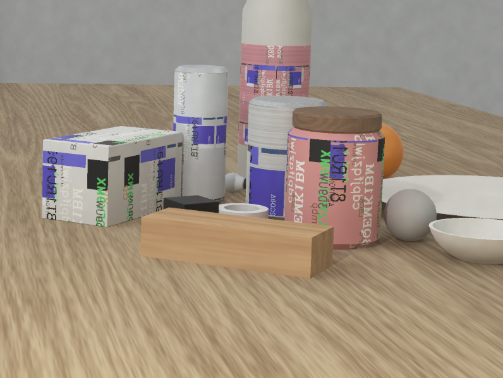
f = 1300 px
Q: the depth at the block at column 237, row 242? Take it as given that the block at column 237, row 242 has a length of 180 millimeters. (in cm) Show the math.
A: Real size ≈ 18.0 cm, as given
Opposite edges: (141, 231), (332, 253)
Size in pixels = sqrt((332 - 141)^2 + (253 - 231)^2) = 192 px
Distance = focal length * real size / size in pixels = 1300 * 18.0 / 192 = 121.9 cm
